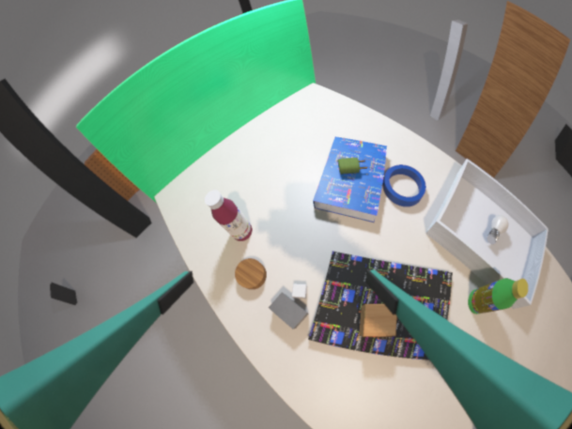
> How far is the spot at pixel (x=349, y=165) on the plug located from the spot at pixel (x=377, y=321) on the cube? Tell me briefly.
About 301 mm apart.
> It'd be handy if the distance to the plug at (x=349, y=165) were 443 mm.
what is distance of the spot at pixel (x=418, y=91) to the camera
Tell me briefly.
Around 1736 mm.
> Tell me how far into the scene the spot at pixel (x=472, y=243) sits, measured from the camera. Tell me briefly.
It's about 352 mm away.
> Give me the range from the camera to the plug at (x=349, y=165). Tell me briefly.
436 mm, roughly.
